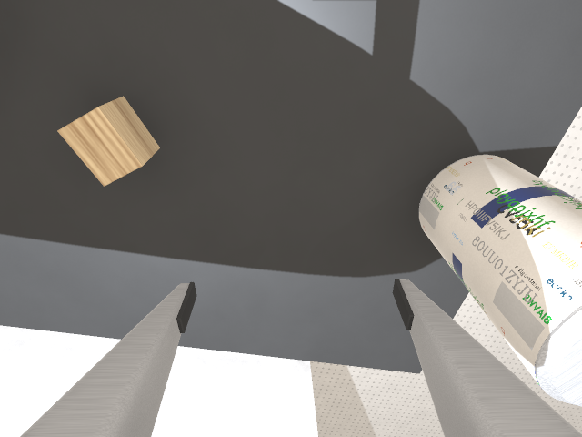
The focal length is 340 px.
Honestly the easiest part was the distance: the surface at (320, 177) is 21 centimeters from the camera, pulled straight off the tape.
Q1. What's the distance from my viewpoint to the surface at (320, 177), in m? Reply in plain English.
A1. 0.21 m from the camera.

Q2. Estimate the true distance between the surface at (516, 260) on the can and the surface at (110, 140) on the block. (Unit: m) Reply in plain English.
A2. It comes to 0.187 m.

